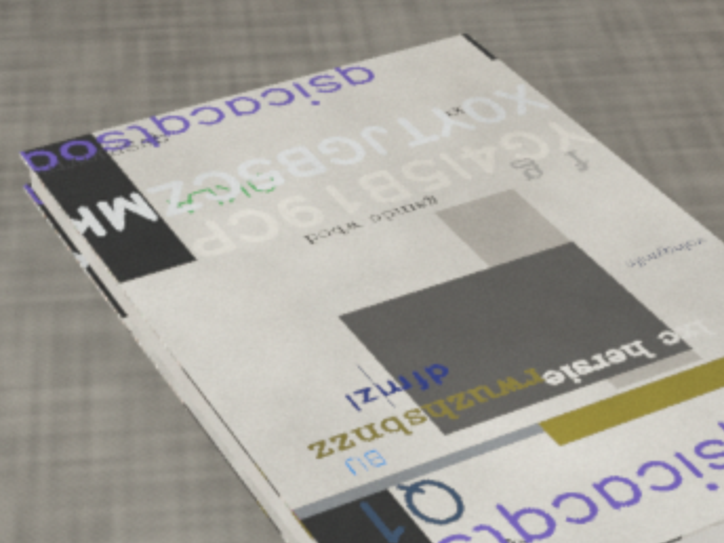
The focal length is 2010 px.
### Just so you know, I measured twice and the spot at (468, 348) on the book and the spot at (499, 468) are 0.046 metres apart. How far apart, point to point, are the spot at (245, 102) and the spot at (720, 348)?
0.173 metres

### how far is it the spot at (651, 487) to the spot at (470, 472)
0.041 metres

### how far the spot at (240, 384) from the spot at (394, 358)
0.039 metres

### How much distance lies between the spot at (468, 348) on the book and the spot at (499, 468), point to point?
0.046 metres

